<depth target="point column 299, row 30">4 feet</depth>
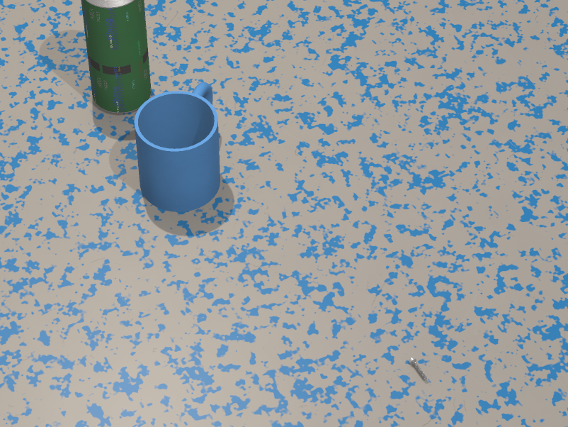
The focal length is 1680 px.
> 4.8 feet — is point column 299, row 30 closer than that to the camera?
yep
